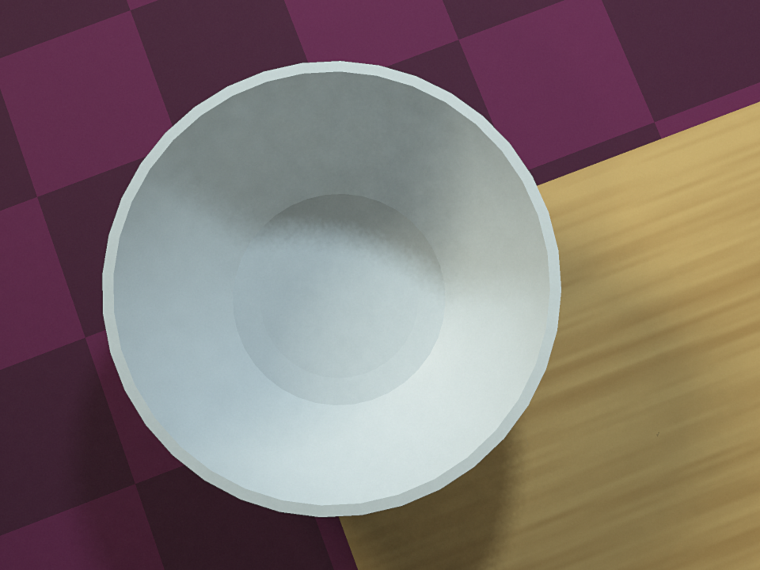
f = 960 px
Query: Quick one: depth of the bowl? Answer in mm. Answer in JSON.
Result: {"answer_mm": 299}
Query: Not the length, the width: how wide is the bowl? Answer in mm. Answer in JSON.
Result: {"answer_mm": 123}
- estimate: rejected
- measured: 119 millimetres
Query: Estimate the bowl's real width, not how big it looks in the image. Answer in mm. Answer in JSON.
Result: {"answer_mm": 119}
